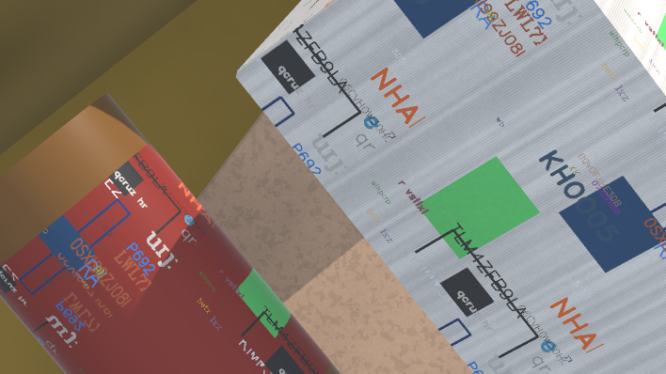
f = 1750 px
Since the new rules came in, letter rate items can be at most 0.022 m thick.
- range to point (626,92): 0.32 m.
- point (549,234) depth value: 0.34 m.
